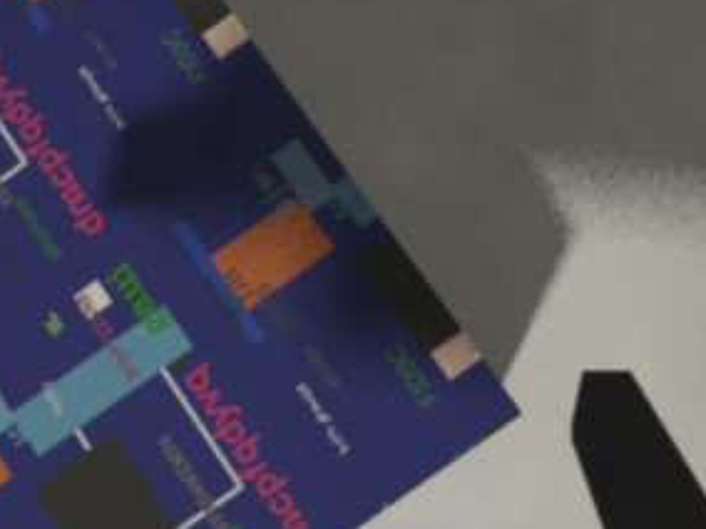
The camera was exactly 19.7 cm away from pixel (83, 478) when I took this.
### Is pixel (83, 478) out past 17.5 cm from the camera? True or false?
true

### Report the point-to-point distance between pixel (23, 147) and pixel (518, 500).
about 13.3 cm

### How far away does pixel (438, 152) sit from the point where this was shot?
about 24.5 cm

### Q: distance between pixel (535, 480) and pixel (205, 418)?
about 8.3 cm

